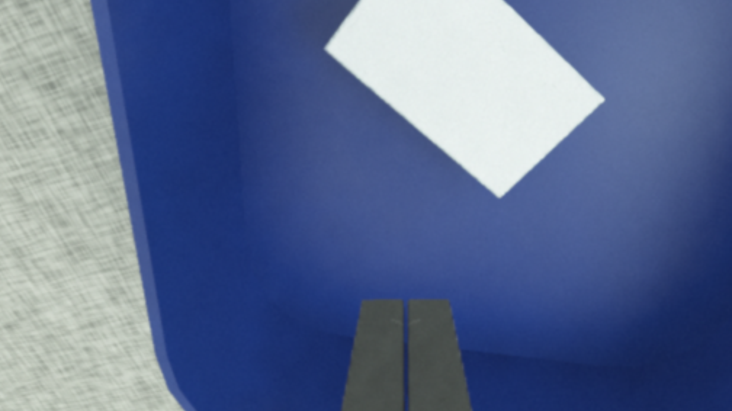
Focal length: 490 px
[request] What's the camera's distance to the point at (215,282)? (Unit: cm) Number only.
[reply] 18.2
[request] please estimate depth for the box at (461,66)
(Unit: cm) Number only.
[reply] 14.2
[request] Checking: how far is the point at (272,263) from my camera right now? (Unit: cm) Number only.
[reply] 21.2
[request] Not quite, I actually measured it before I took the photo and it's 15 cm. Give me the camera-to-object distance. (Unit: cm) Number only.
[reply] 15
